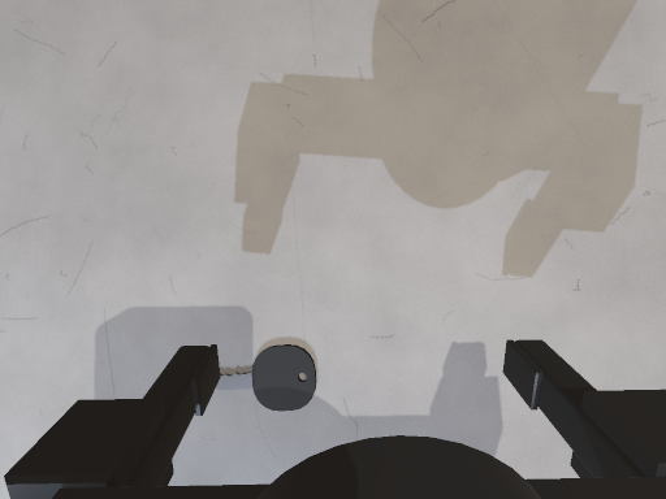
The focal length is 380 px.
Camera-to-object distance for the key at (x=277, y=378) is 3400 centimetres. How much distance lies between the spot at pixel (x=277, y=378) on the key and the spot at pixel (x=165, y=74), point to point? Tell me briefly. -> Approximately 14.9 centimetres.
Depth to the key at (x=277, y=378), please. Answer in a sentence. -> It looks closer to 16.6 centimetres, so I'd double-check that 3400 centimetres.
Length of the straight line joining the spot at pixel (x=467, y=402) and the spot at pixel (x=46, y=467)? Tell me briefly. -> The distance is about 14.4 centimetres.
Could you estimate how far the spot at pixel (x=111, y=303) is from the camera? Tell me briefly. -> I'd estimate 17.7 centimetres.
